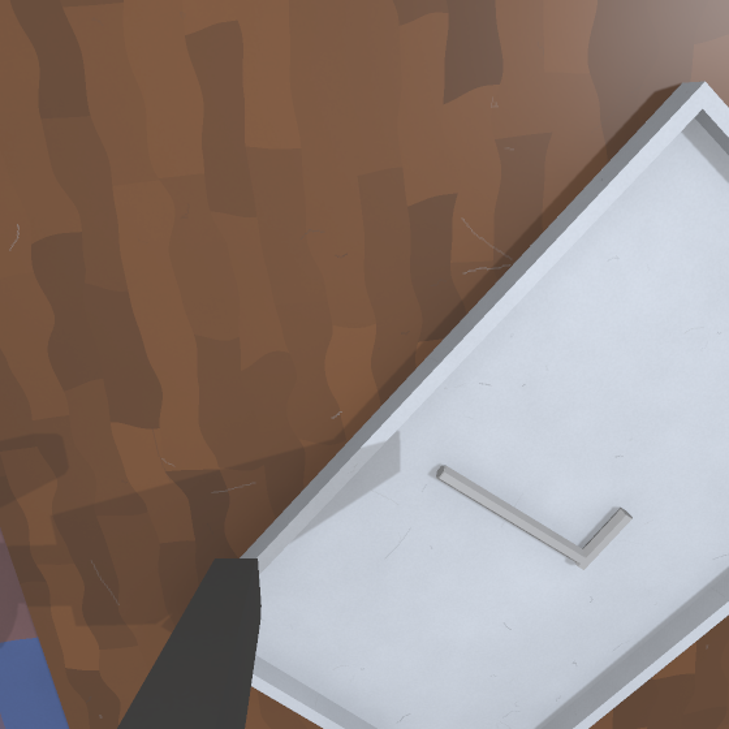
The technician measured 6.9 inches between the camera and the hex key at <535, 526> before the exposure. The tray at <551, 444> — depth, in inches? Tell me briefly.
6.7 inches from the camera.
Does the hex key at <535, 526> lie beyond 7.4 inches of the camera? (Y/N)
N
